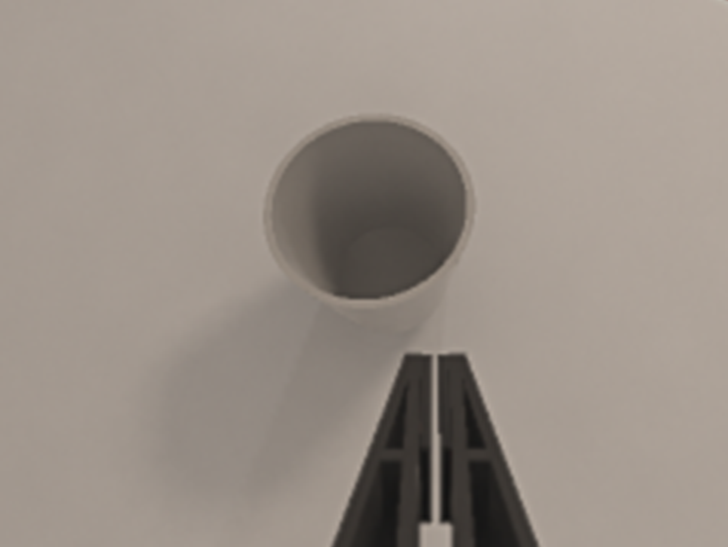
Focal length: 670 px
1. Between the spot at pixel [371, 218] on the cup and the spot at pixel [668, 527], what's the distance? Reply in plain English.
Estimated: 0.185 m.
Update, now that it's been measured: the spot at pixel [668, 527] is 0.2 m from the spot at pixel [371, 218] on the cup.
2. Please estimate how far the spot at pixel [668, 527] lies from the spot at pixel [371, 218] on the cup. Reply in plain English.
0.2 m, going by the figure you gave.
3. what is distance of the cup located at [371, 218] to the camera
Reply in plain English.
0.352 m.
